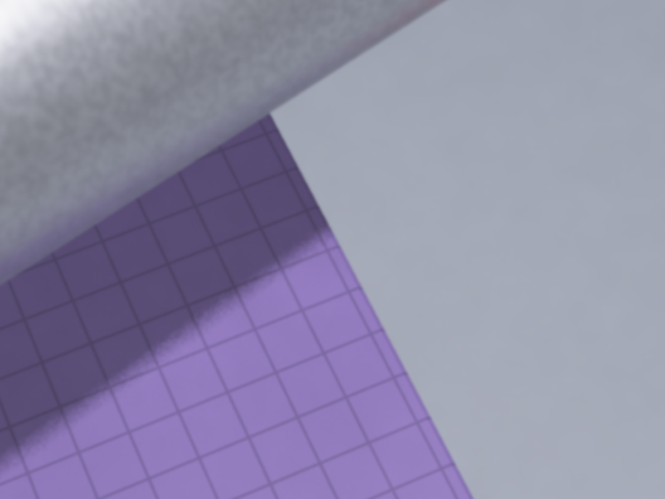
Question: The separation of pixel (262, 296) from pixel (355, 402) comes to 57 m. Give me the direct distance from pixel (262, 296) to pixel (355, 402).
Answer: It looks closer to 57 mm, so I'd double-check that 57 m.

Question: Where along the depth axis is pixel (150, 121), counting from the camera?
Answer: Around 194 mm.

